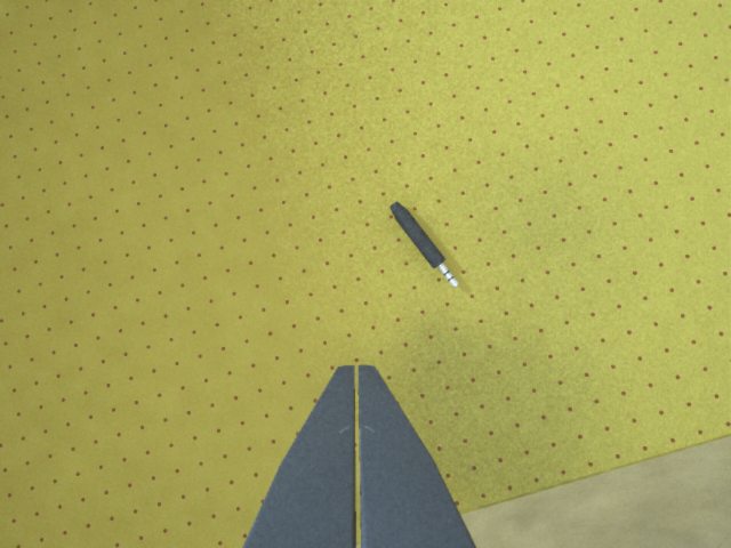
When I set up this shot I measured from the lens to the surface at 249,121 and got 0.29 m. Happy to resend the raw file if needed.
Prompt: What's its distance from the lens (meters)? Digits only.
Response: 0.29

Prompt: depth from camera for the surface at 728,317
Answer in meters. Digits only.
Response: 0.248

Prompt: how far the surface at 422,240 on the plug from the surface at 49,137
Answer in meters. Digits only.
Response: 0.262

